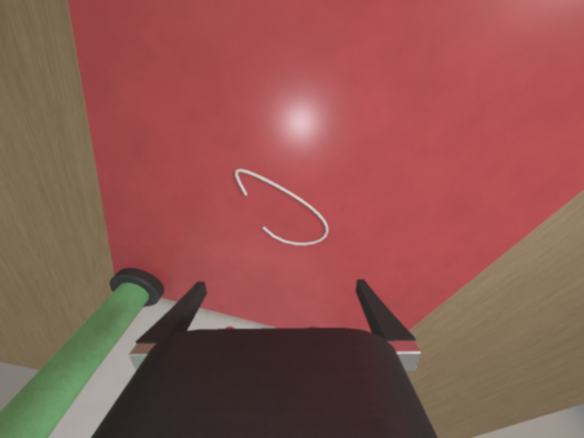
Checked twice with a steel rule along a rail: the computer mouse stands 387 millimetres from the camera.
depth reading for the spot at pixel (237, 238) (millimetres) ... 328
